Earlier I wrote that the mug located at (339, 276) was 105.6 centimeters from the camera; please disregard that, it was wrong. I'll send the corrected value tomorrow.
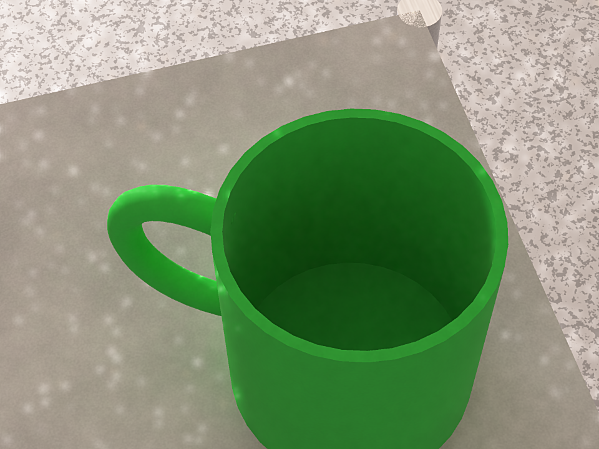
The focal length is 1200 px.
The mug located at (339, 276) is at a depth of 38.5 centimeters.
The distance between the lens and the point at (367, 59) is 43.8 centimeters.
